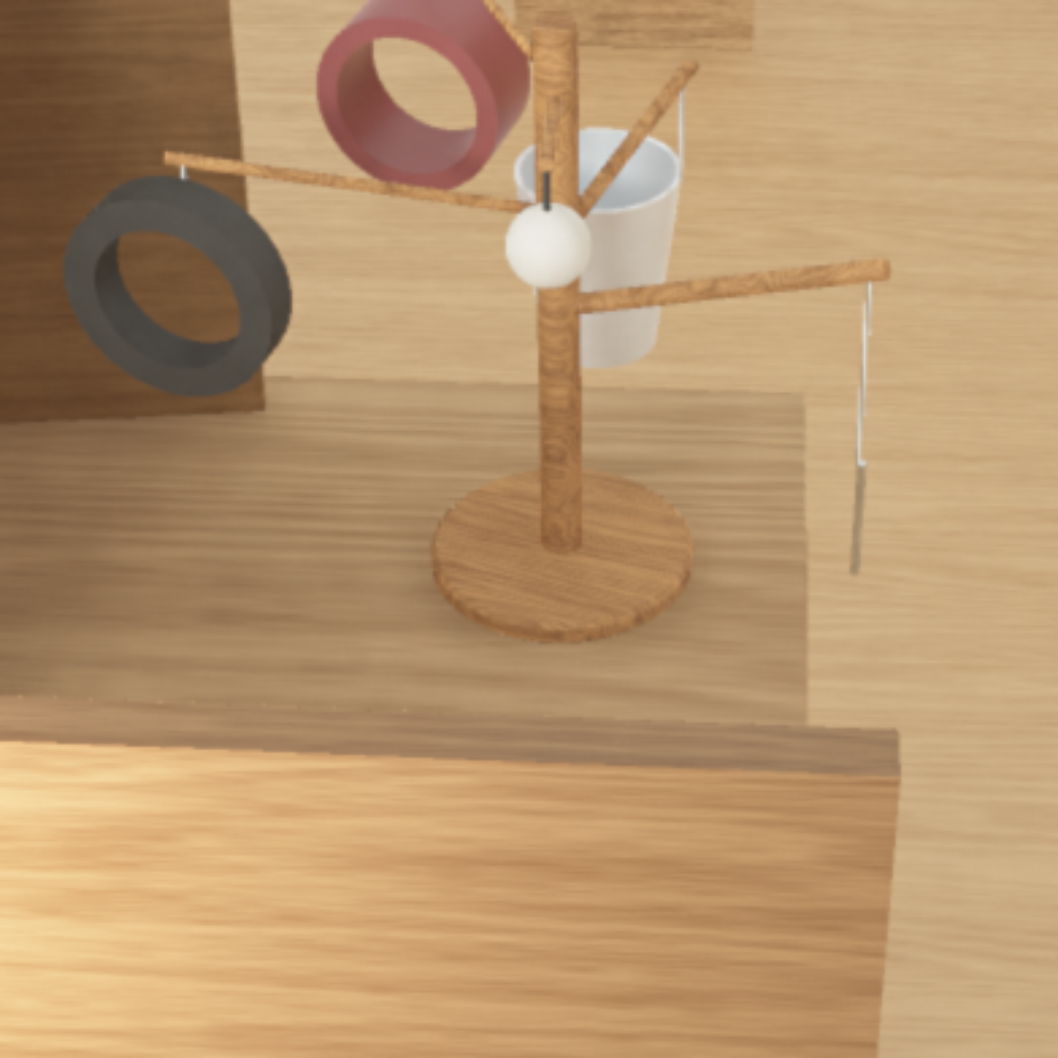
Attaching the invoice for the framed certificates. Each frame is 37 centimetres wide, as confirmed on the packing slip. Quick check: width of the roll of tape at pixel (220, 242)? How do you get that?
Distance from the camera ~ 127.6 cm
Endpoints: (98, 204), (260, 367)
Size in the image = sqrt((260 - 98)**2 + (367 - 204)**2) = 230 px
Focal length ~ 2710 px
Physical size = distance from the camera * size in the image / focal length = 127.6 * 230 / 2710 = 10.8 cm
